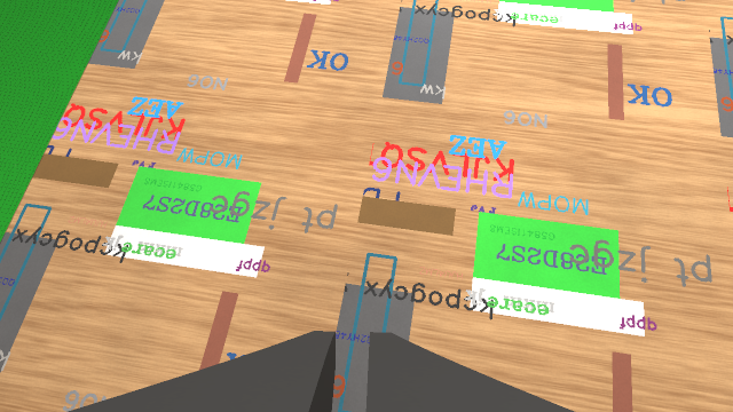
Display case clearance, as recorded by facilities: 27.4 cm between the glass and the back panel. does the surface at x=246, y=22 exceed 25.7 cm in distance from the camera Yes.
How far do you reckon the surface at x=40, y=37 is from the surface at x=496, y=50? 121.7 cm.
